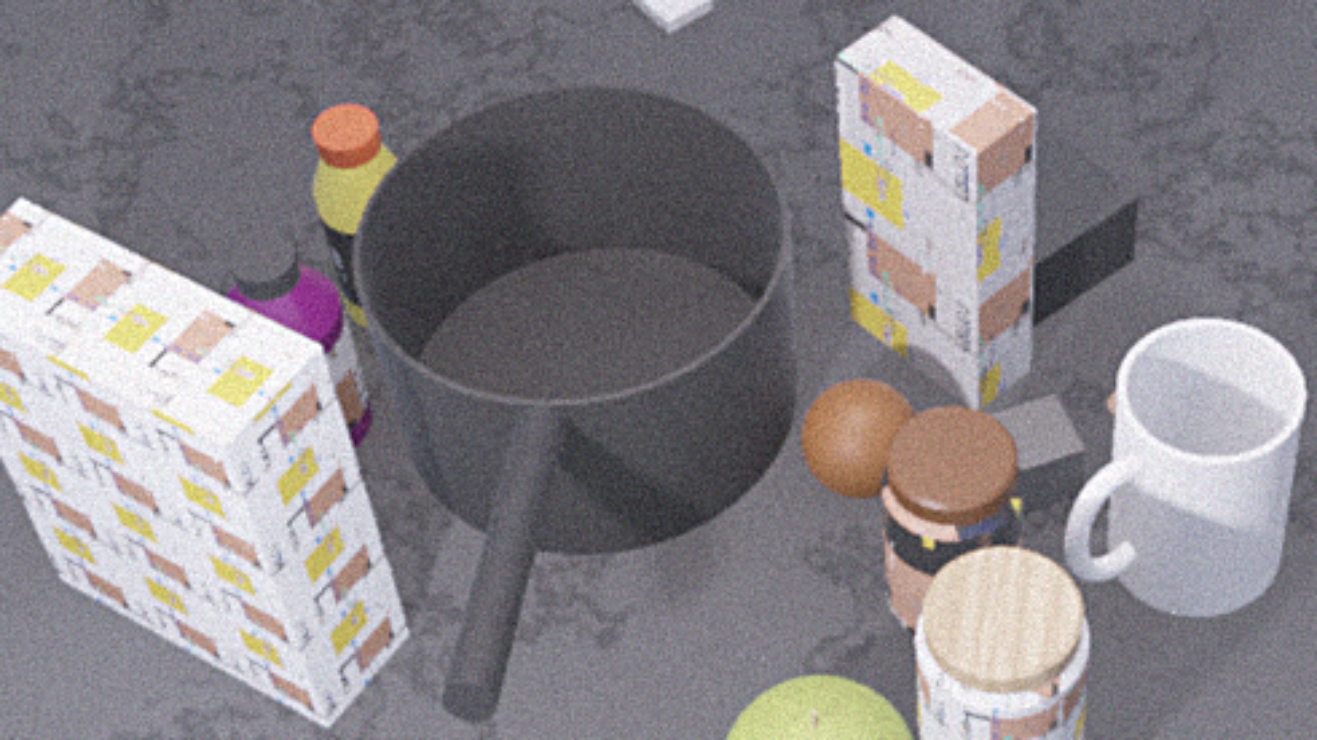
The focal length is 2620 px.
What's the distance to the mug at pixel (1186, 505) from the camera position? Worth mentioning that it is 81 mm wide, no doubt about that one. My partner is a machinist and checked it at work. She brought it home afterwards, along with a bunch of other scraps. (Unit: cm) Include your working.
Actual size = 8.1 cm (from the question)
Endpoints: (1117, 438), (1289, 497)
Size in pixels = √((1289 − 1117)² + (497 − 438)²) = 182 px
Depth = focal length × actual size / size in pixels = 2620 × 8.1 / 182 = 116.6 cm
